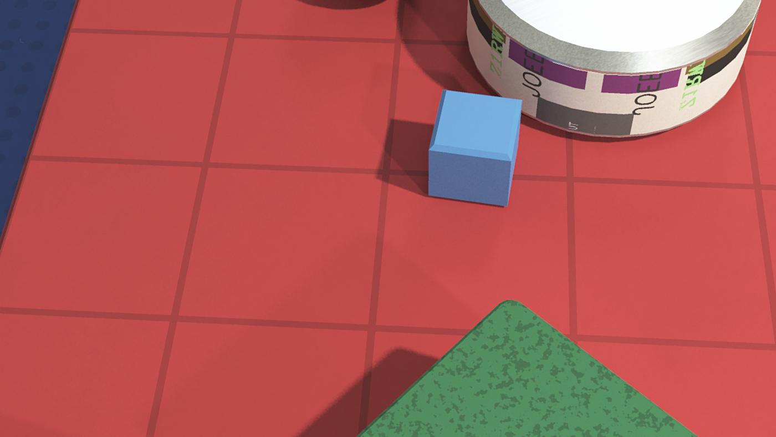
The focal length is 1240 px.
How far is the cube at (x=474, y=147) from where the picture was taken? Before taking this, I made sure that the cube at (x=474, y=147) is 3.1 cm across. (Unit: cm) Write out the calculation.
Actual size ≈ 3.1 cm, as given
Endpoints: (431, 141), (516, 153)
Apparent size = √((516 - 431)² + (153 - 141)²) = 86 px
Depth = focal length × actual size / apparent size = 1240 × 3.1 / 86 = 44.7 cm
